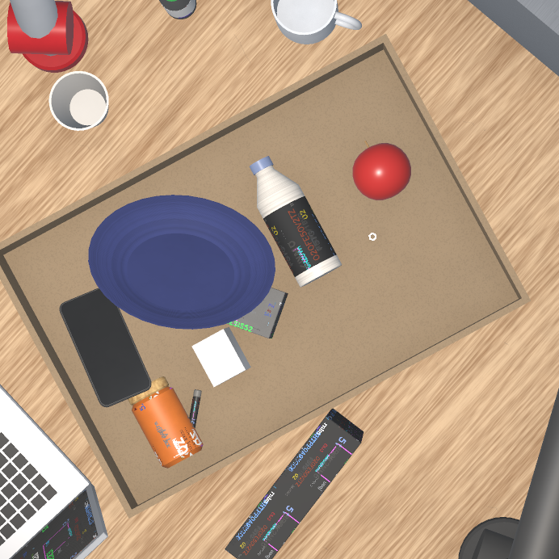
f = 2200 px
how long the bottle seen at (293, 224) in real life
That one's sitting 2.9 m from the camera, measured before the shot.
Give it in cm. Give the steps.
Depth = 290.0 cm (from the question)
Edges: (258, 160), (321, 276)
Size in the image = √((321 - 258)² + (276 - 160)²) = 132 px
True size = depth · size in the image / focal length = 290.0 · 132 / 2200 = 17.4 cm
